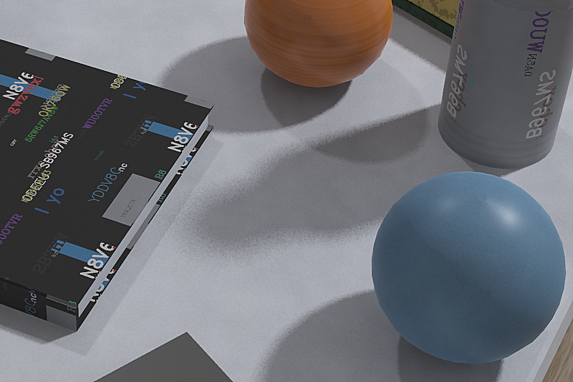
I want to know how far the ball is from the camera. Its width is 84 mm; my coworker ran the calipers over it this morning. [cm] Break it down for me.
Physical span = 8.4 cm (given)
Opposite edges: (400, 199), (537, 337)
Span in the image = sqrt((537 - 400)^2 + (337 - 199)^2) = 194 px
Focal length ≈ 1390 px
Distance from the camera = focal length * physical span / span in the image = 1390 * 8.4 / 194 = 60.2 cm
